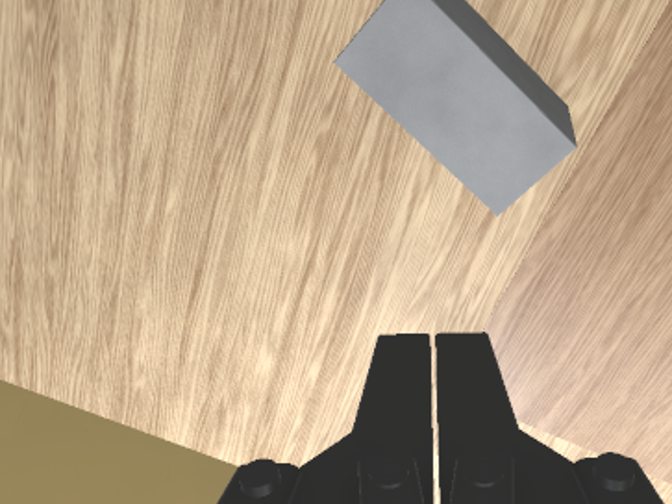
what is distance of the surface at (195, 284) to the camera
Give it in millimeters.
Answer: 572mm
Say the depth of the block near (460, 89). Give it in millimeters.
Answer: 341mm
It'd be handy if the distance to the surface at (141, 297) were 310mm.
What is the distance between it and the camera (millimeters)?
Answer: 595mm
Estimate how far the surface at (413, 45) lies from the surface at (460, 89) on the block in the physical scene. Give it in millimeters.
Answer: 35mm
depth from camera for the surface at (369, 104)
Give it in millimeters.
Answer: 451mm
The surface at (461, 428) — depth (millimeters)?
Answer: 81mm
